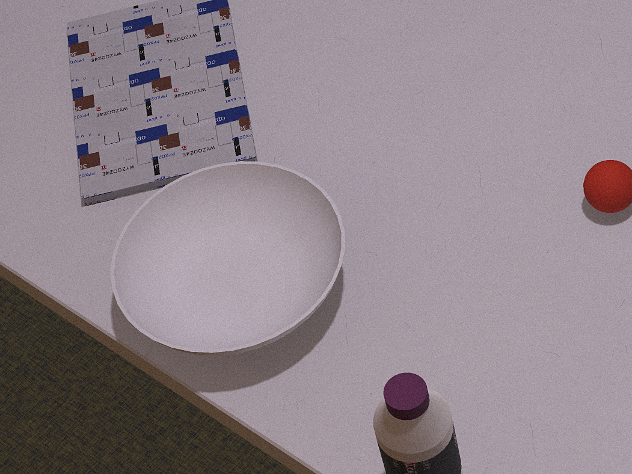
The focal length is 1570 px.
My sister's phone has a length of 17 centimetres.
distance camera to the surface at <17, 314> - 224.3 centimetres
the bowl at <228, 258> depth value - 131 centimetres
